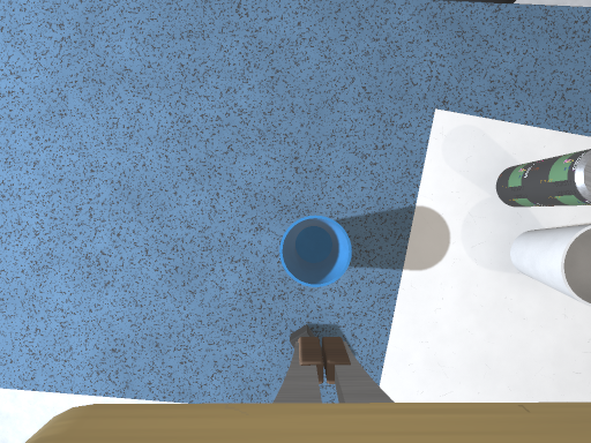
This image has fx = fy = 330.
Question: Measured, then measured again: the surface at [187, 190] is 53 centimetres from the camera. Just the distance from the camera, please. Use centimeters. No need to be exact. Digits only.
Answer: 53

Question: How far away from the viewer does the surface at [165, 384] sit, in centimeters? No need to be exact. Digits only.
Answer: 54

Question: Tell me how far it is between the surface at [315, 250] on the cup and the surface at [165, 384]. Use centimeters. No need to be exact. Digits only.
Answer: 33

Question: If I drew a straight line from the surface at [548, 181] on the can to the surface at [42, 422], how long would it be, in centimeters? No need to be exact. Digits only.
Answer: 233

